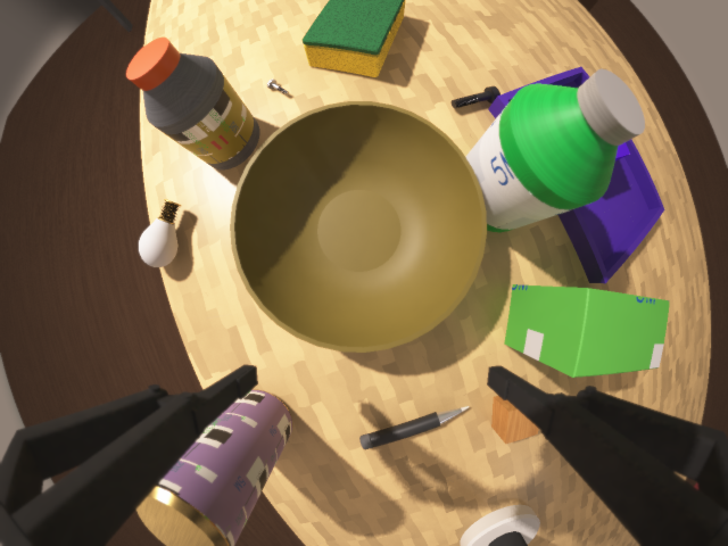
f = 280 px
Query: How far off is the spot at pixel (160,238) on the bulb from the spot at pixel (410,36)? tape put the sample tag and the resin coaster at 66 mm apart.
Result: about 284 mm
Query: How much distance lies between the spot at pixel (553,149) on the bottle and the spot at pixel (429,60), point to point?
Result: about 180 mm
